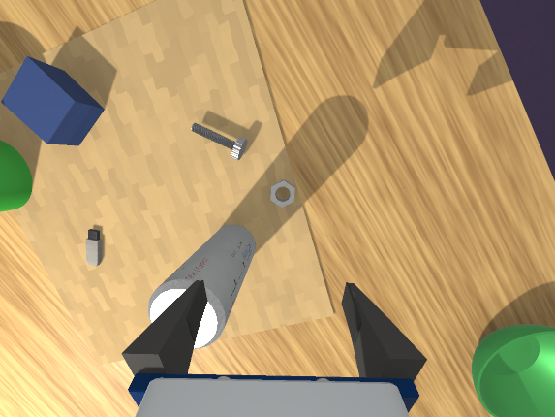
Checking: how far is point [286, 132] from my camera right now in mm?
245
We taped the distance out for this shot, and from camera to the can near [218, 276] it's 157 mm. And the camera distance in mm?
157
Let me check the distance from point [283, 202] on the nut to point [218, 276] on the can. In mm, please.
114
